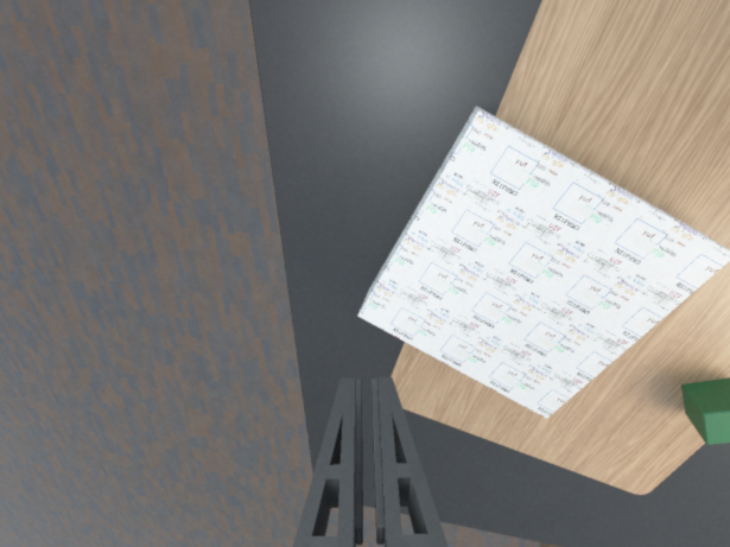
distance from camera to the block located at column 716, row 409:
39.5 cm.
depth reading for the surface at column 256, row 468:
213.8 cm.
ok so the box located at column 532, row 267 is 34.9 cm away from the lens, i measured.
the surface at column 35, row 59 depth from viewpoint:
134.6 cm.
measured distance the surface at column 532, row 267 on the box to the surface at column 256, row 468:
224.1 cm.
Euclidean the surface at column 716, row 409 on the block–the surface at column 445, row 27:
47.3 cm.
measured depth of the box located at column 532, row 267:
34.9 cm.
